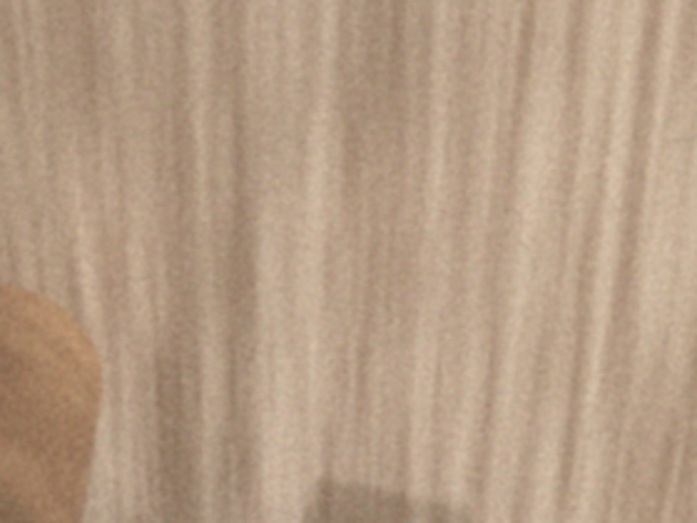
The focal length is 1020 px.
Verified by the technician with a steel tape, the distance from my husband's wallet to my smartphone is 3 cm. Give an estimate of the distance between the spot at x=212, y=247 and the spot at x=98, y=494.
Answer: 4 cm
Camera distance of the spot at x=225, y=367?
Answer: 14 cm
